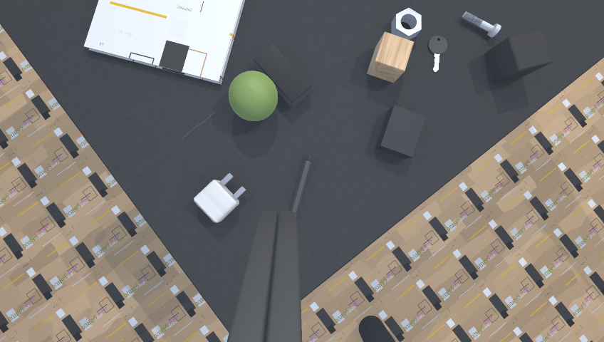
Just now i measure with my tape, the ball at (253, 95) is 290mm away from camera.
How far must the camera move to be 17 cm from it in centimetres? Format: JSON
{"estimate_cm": 12}

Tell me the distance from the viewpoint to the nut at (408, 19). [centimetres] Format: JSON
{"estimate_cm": 35.2}

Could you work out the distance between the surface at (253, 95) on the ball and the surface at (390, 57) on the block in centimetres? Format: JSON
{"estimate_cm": 16.4}

